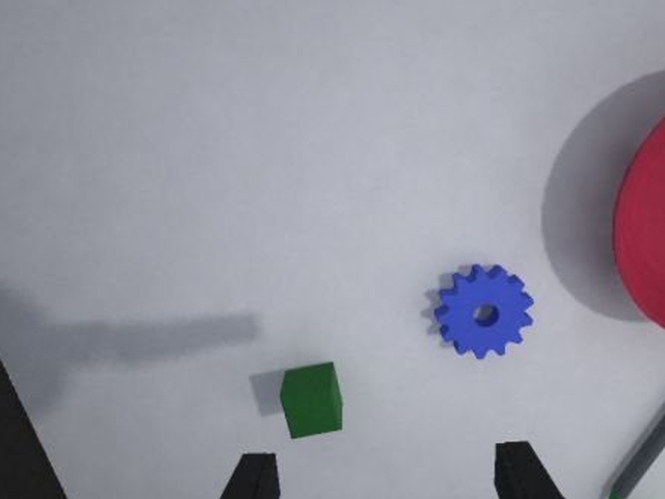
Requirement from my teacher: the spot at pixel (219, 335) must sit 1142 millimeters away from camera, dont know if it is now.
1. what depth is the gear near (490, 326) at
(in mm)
251 millimeters
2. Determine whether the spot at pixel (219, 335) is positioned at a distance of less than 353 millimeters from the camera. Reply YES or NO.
YES
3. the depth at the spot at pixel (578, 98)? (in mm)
227 millimeters
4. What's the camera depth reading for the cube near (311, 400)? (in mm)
247 millimeters
